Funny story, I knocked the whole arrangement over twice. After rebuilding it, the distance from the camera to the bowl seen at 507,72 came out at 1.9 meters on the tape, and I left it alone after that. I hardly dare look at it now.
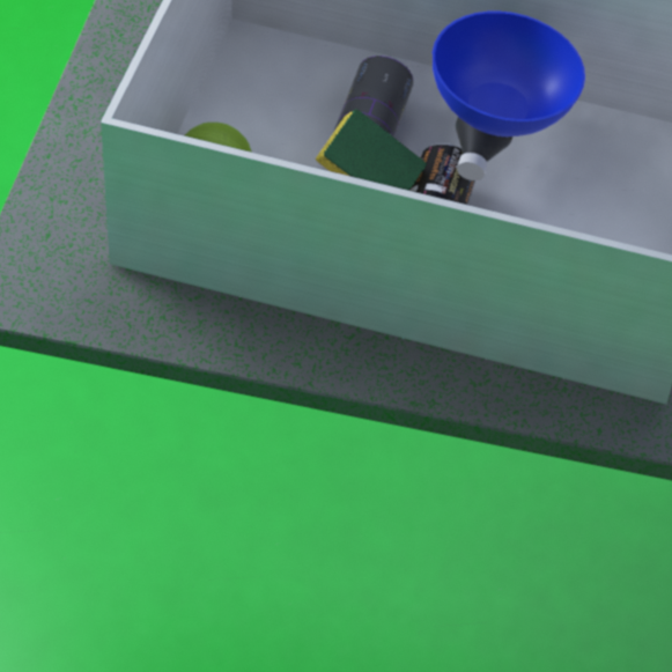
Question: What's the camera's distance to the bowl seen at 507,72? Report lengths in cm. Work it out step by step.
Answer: Distance from the camera = 190.0 cm (your figure)
So the depth is 190.0 cm.
